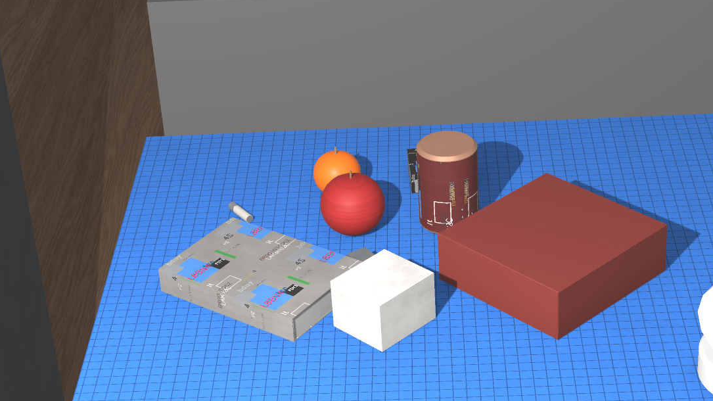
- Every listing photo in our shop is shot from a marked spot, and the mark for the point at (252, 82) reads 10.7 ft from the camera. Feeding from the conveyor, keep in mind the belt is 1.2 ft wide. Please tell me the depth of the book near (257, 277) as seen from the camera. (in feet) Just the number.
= 8.3
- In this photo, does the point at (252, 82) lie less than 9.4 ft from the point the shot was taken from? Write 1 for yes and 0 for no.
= 0
